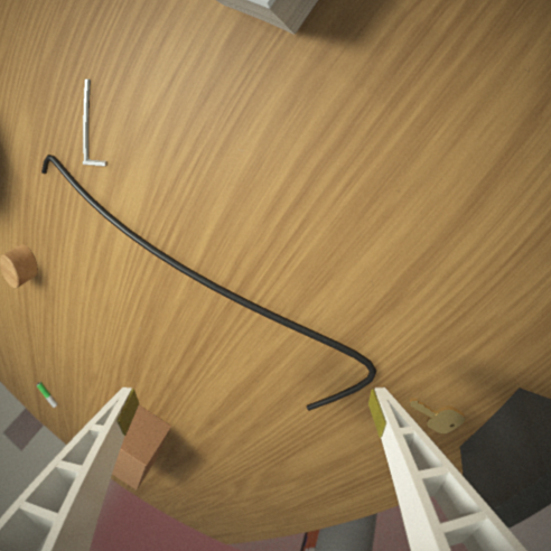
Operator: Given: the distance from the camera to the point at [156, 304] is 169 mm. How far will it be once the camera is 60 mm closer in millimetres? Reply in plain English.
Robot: It works out to 109 mm.
